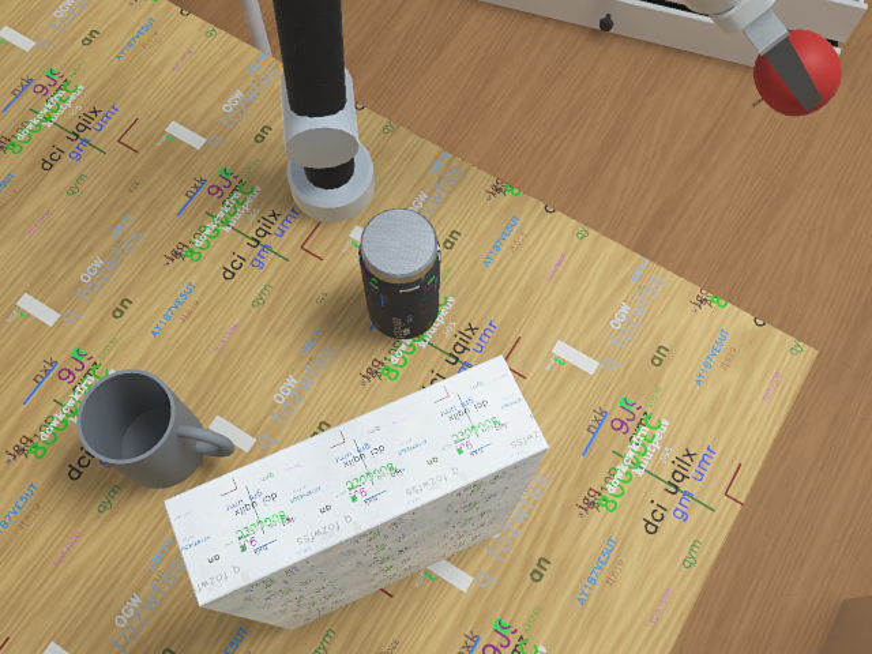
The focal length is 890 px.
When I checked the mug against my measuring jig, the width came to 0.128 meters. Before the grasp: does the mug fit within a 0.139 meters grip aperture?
Yep
